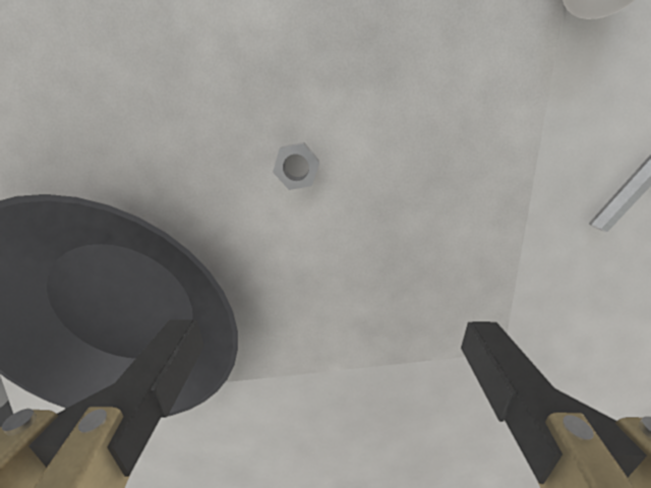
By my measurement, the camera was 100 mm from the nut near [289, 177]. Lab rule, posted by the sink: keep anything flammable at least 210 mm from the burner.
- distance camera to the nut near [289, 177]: 100 mm.
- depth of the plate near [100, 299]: 122 mm.
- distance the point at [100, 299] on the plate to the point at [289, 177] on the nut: 99 mm.
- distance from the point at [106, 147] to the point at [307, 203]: 73 mm.
